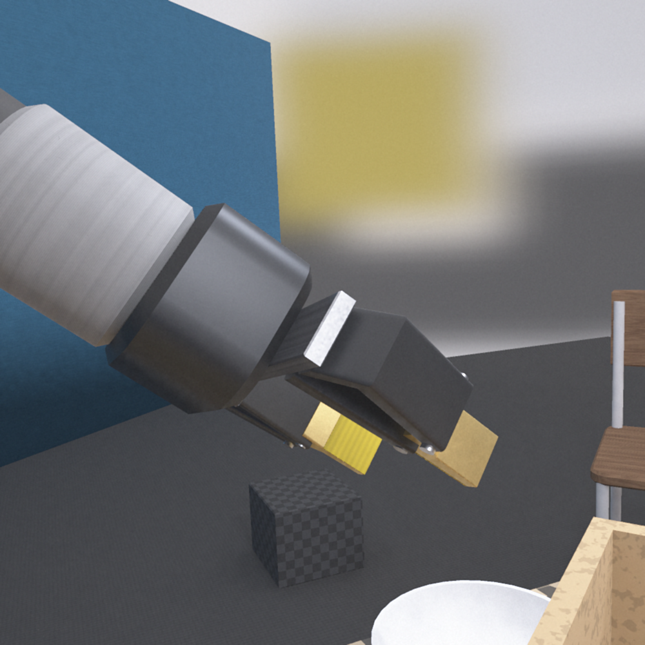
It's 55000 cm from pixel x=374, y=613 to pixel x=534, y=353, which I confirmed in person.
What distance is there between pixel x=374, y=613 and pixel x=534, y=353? I think there's been a mix-up: it looks like 391.4 cm, not 55000 cm.
